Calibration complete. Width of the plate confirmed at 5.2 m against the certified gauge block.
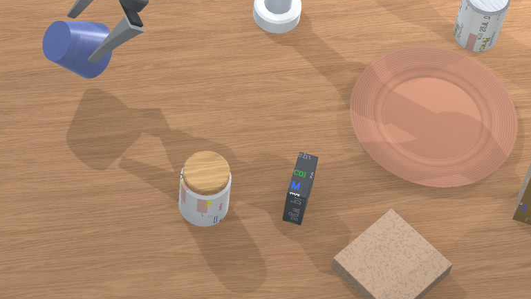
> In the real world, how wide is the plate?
It looks closer to 0.3 m, so I'd double-check that 5.2 m.
